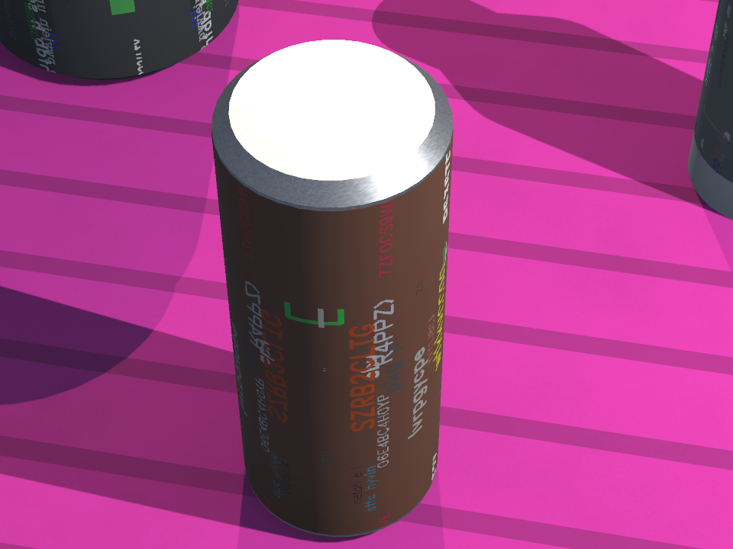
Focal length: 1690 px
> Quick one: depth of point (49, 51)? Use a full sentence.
The depth of point (49, 51) is 561 millimeters.
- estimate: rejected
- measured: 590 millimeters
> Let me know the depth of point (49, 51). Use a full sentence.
The camera sees point (49, 51) at a depth of 590 millimeters.
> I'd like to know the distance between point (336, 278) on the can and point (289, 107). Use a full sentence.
Going straight from point (336, 278) on the can to point (289, 107) covers 41 millimeters.
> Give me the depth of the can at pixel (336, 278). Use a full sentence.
The can at pixel (336, 278) is at a depth of 390 millimeters.
